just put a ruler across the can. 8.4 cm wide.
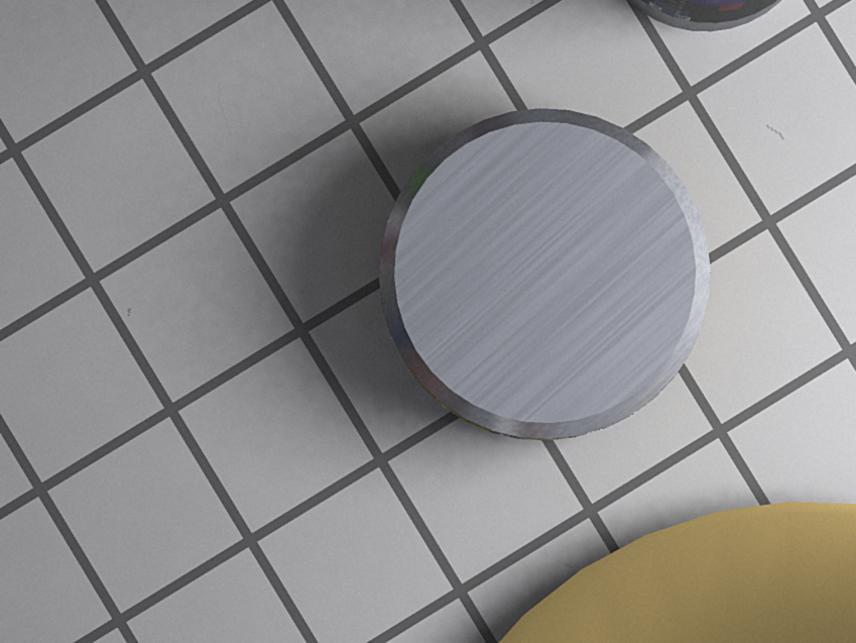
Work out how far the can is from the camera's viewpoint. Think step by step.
True size ≈ 8.4 cm (as stated)
Edge pixels: (397, 347), (692, 200)
Apparent size = √((692 - 397)² + (347 - 200)²) = 330 px
Focal length ≈ 2810 px
Distance from the camera = focal length · true size / apparent size = 2810 · 8.4 / 330 = 71.5 cm
